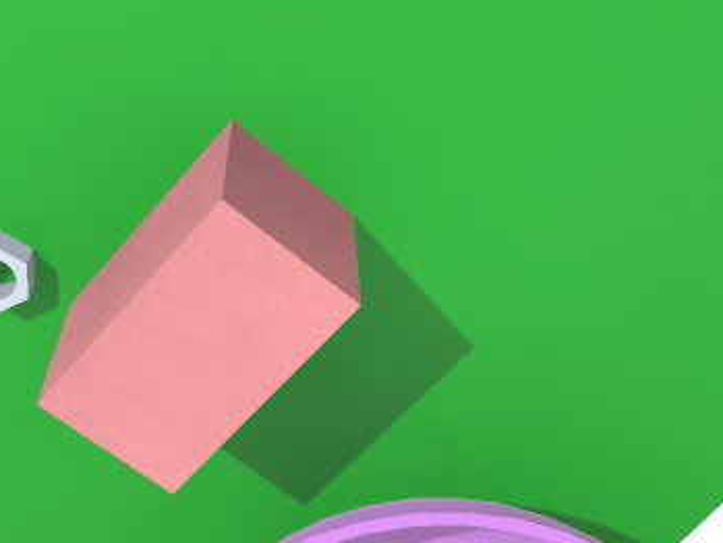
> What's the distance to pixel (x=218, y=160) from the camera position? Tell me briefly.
Roughly 21.3 cm from the viewpoint.
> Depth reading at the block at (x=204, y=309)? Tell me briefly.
Maybe 20.2 cm.
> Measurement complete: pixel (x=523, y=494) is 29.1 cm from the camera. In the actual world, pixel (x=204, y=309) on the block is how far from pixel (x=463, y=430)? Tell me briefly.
Straight line: 8.5 cm.
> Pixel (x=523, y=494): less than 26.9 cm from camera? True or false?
False.
